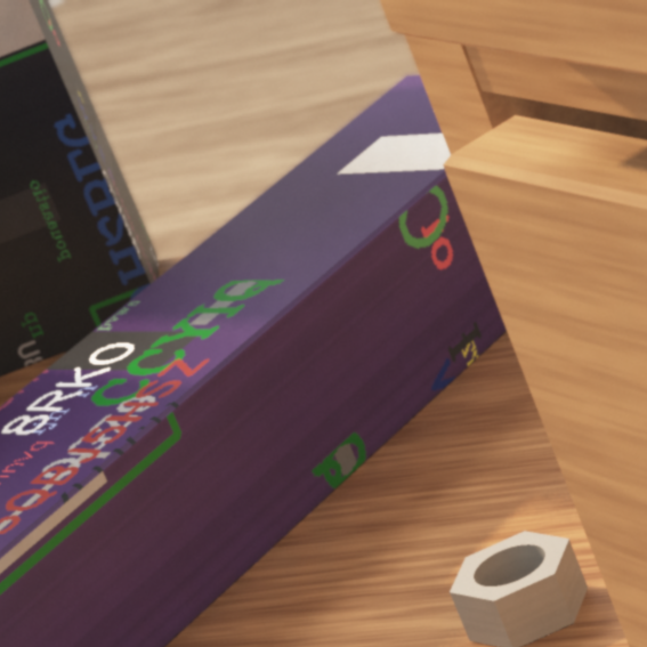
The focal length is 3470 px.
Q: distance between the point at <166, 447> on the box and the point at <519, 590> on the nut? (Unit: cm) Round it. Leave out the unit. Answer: 8
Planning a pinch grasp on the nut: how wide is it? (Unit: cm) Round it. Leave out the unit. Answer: 2
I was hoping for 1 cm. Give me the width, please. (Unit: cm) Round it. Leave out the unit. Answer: 2
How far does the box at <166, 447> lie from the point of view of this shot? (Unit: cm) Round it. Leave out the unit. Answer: 63
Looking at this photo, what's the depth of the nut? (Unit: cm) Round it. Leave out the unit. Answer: 58
